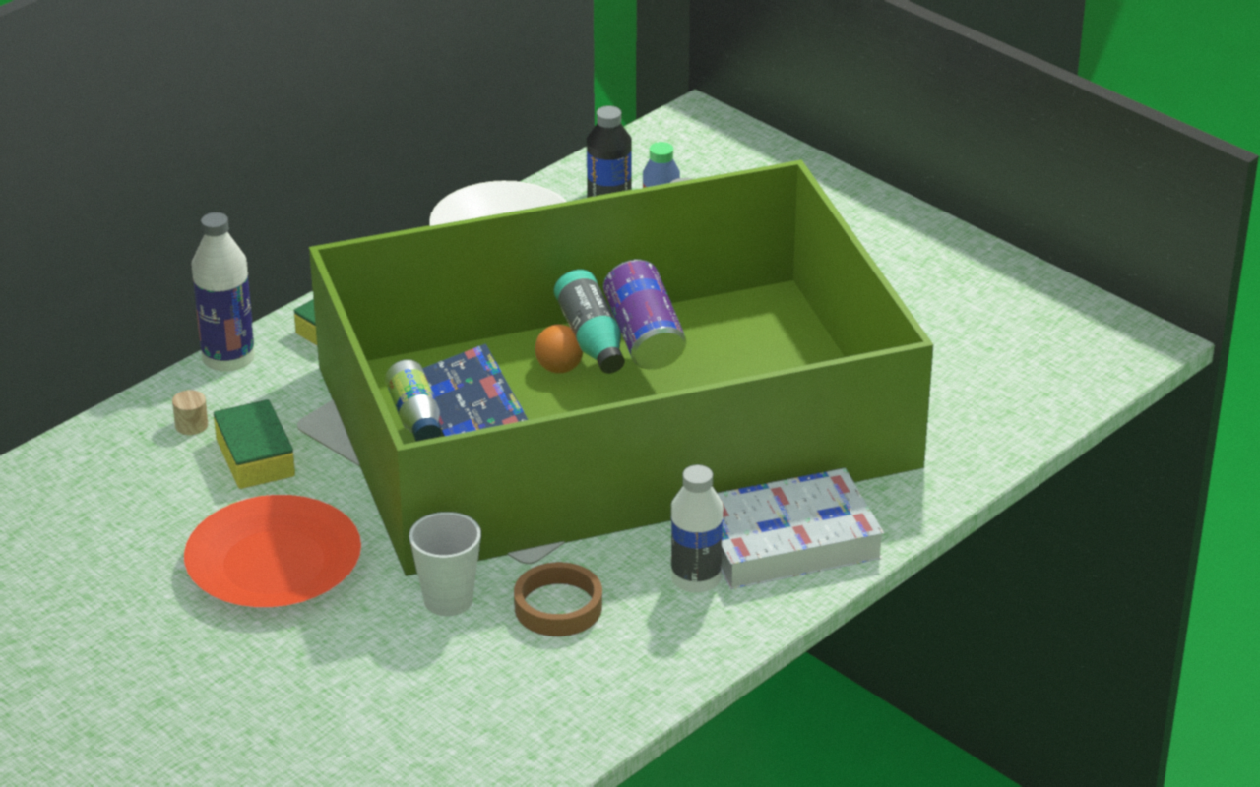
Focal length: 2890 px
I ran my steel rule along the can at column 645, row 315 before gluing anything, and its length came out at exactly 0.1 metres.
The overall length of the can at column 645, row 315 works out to 0.1 metres.
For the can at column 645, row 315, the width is 0.05 metres.
